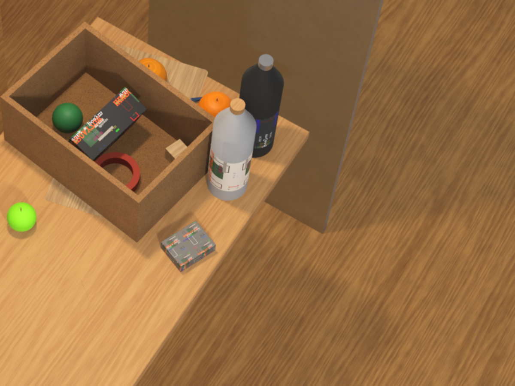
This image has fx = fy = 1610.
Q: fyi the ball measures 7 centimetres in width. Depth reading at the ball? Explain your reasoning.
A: Actual span = 7.0 cm (from the question)
Edges: (52, 117), (82, 117)
Apparent span = 82 - 52 = 30 px
Depth = focal length × actual span / apparent span = 1610 × 7.0 / 30 = 375.7 cm
